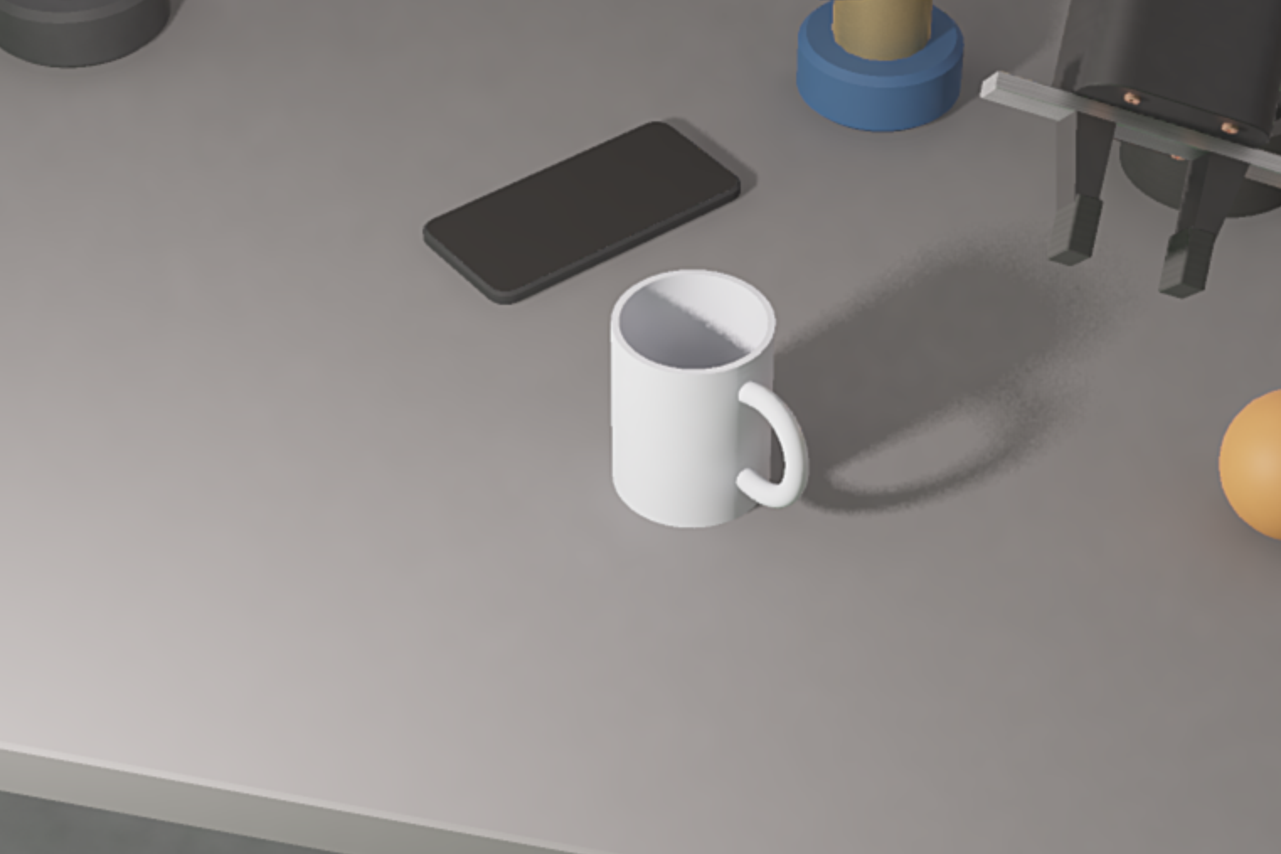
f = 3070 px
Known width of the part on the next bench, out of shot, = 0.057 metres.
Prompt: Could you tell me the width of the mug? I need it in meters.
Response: 0.07

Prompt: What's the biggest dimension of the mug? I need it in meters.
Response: 0.11

